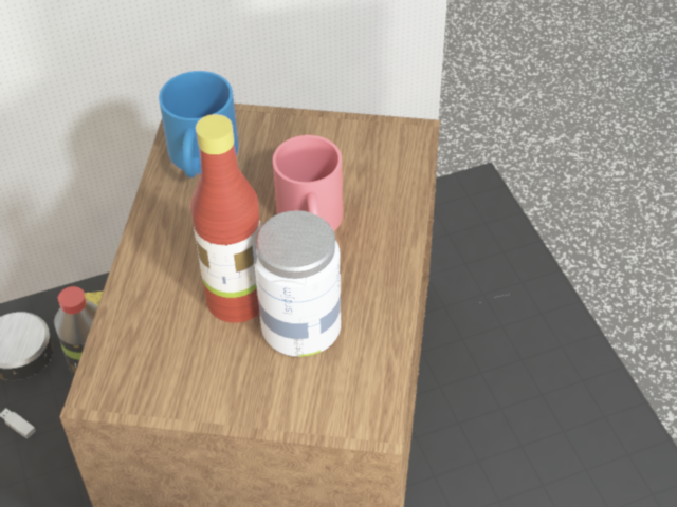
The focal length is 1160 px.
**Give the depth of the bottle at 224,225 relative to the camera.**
101.1 centimeters

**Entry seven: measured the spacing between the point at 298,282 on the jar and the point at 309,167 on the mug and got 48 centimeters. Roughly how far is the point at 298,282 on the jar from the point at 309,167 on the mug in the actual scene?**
48 centimeters

